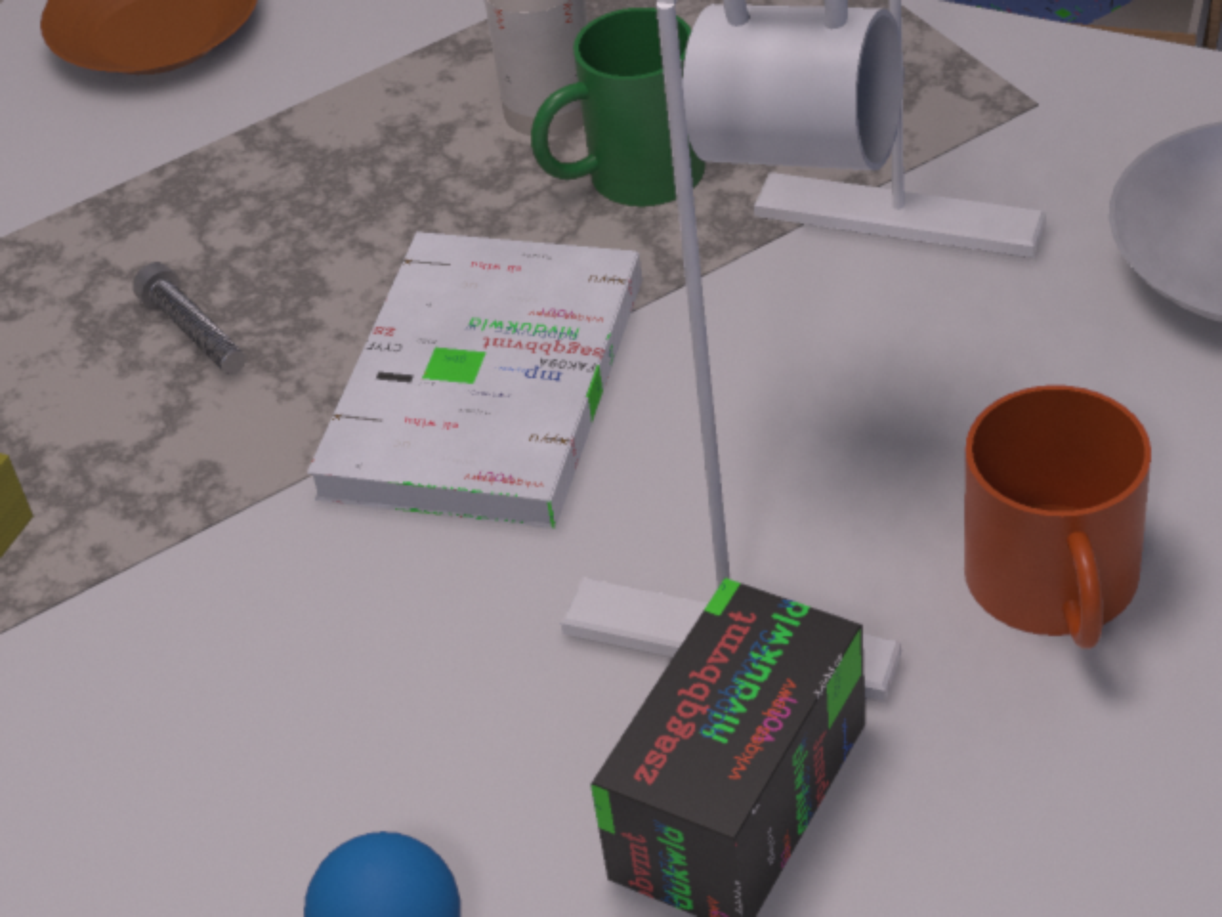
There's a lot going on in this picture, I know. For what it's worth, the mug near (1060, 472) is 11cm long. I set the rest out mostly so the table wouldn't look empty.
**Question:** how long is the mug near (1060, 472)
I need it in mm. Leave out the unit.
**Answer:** 110

